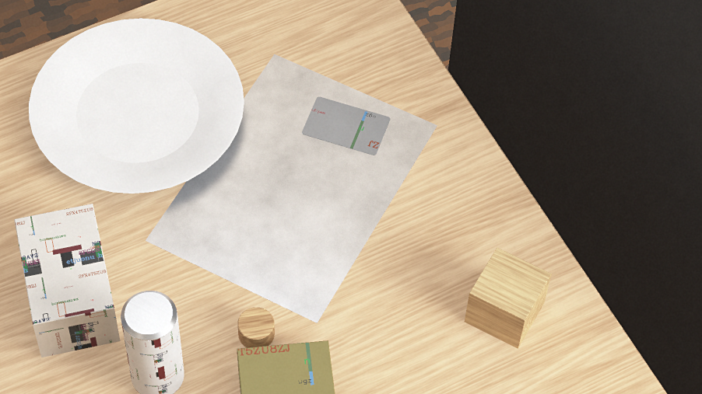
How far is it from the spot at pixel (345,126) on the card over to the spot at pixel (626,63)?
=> 0.32 meters.
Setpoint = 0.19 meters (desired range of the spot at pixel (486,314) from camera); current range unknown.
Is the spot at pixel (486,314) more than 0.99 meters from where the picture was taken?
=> Yes.
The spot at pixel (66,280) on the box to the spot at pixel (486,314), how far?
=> 0.42 meters.
